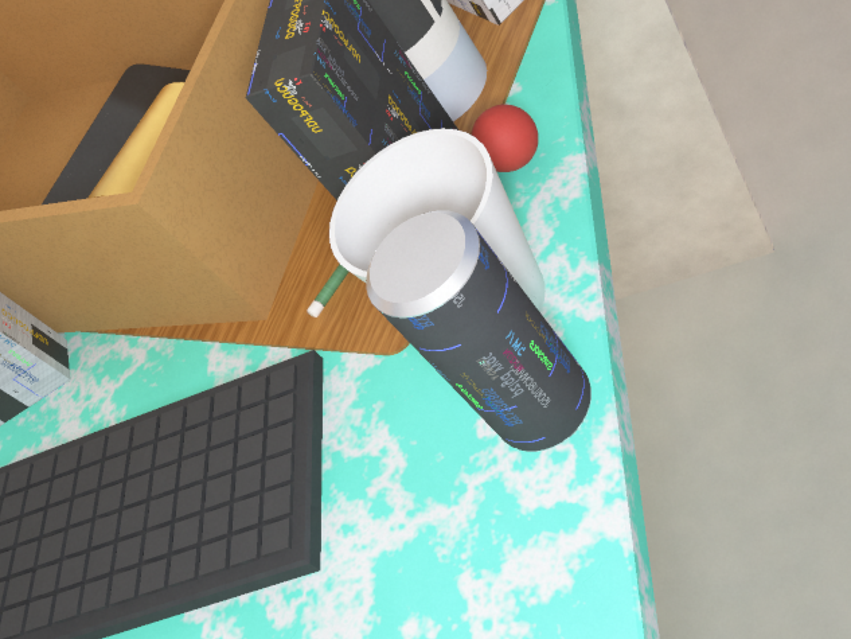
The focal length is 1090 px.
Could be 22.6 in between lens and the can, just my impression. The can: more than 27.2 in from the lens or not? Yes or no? No.
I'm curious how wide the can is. The can: about 2 in.
